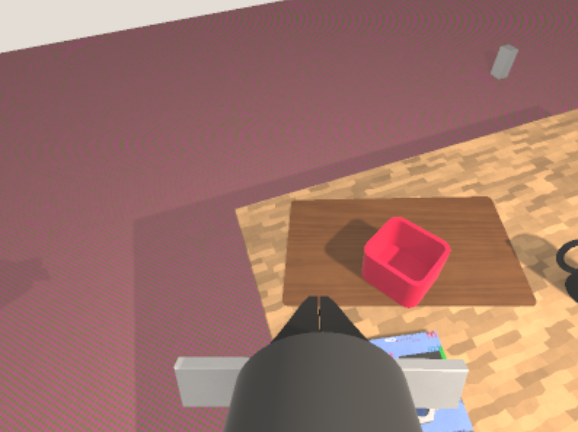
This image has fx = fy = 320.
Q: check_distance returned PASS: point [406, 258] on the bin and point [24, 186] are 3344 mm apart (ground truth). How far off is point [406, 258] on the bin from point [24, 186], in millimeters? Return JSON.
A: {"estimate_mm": 3344}
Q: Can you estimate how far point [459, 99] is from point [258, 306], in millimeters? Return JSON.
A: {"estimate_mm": 2781}
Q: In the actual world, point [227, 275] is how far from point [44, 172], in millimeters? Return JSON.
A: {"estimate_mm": 2117}
